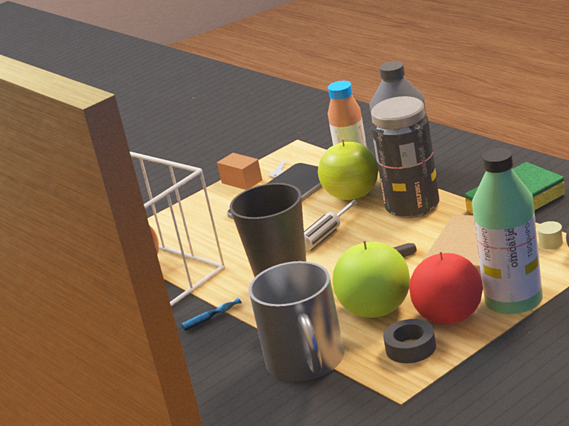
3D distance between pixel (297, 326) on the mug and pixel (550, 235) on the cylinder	0.3 m
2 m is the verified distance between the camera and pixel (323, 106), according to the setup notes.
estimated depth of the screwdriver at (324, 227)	1.6 m
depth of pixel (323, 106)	2 m
